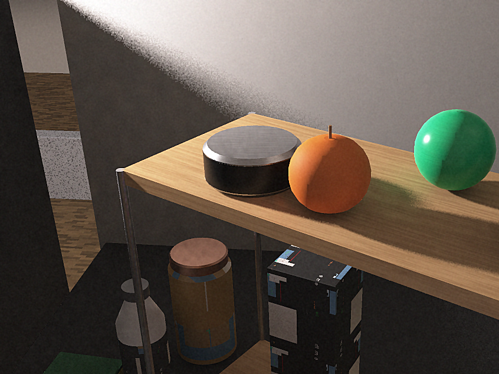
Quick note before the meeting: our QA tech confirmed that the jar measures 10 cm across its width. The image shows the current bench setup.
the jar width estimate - 10 cm
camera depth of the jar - 108 cm
